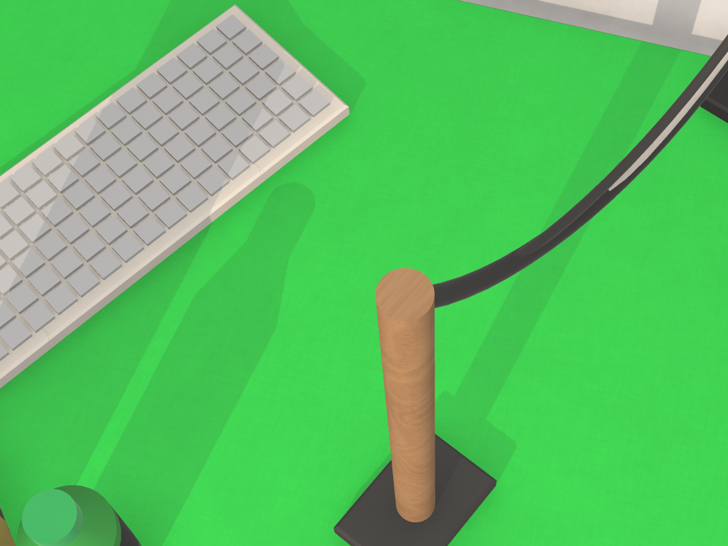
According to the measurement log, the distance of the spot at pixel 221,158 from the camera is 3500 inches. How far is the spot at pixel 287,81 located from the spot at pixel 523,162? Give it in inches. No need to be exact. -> 7 inches
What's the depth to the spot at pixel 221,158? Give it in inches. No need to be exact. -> About 36 inches, going by the photo. Is 3500 inches a typo?
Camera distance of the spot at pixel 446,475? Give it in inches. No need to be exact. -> 31 inches
